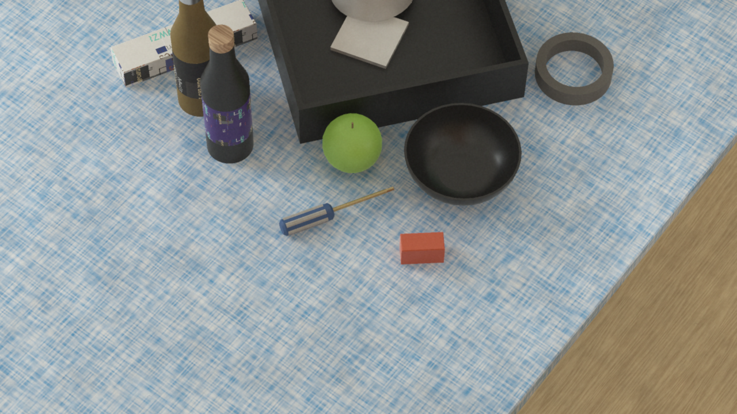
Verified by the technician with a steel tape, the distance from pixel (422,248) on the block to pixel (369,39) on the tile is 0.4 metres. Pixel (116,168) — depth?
About 2.94 metres
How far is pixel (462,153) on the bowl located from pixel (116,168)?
About 0.52 metres
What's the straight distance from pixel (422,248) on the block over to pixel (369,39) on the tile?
0.4 metres
